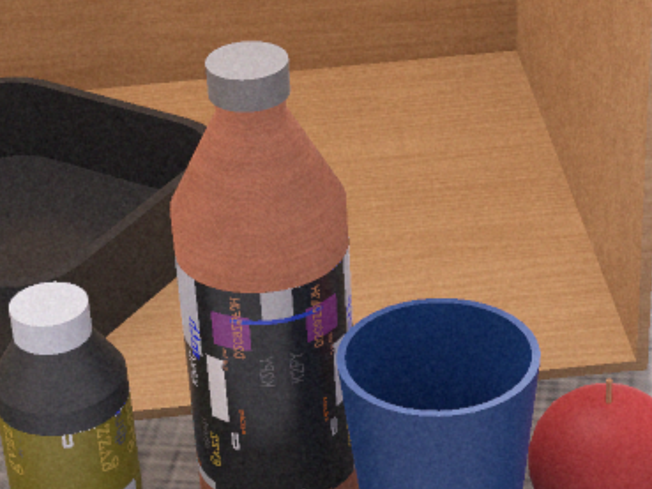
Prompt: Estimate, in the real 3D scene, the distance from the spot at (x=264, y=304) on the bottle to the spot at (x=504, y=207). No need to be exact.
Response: Close to 11 in.

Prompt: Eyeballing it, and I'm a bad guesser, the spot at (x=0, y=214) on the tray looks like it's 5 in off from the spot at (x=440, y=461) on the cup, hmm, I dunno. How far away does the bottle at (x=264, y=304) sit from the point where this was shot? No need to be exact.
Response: I'd say 30 in.

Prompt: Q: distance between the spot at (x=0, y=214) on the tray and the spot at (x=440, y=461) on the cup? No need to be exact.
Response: Close to 15 in.

